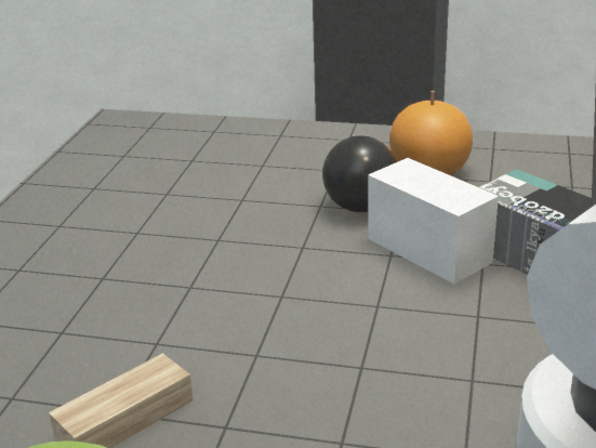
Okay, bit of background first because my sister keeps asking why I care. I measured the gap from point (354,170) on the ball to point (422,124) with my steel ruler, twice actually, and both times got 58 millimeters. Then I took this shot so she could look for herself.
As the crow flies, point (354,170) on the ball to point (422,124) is 58 millimeters.
